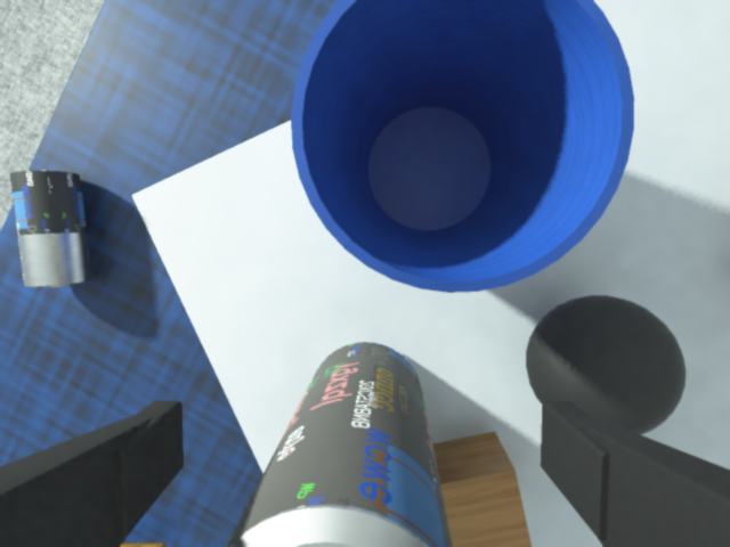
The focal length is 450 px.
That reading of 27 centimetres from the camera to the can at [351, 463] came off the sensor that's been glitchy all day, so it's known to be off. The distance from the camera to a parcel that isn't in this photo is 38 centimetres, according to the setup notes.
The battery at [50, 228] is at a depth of 19 centimetres.
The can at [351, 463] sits 10 centimetres from the camera.
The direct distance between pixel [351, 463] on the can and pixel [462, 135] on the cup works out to 15 centimetres.
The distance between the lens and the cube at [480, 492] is 18 centimetres.
